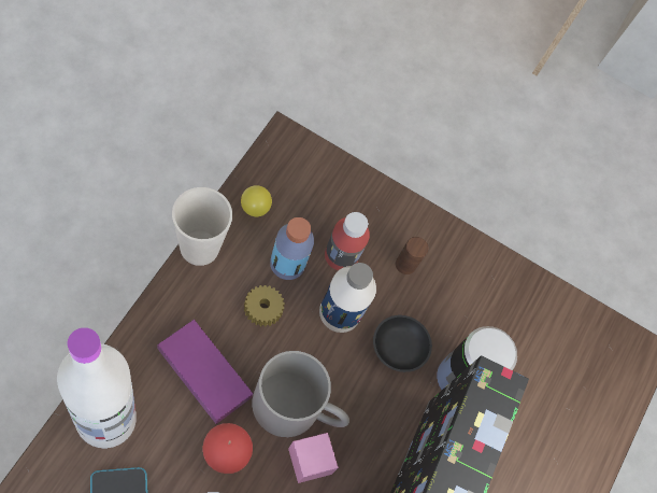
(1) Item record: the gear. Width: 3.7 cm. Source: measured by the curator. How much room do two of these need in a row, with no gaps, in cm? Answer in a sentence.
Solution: Going by the figure you gave, it's 7.4 cm.
